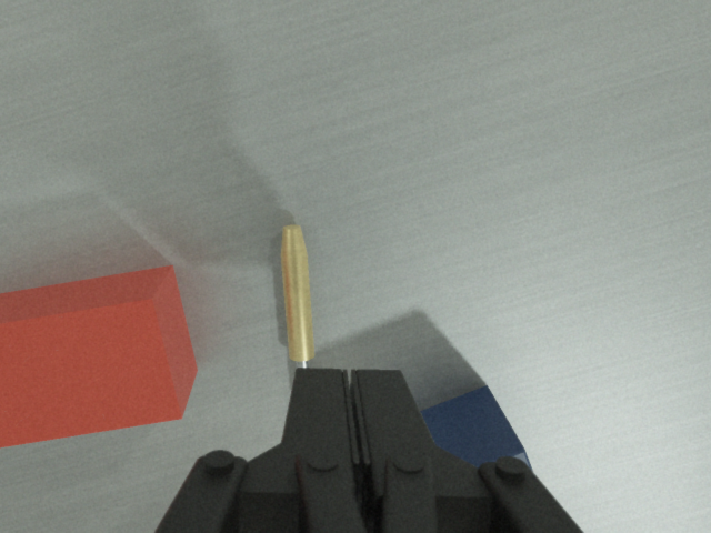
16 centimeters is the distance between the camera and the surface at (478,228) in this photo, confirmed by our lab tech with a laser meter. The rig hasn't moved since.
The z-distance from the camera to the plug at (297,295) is 15.5 centimeters.
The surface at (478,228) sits 16 centimeters from the camera.
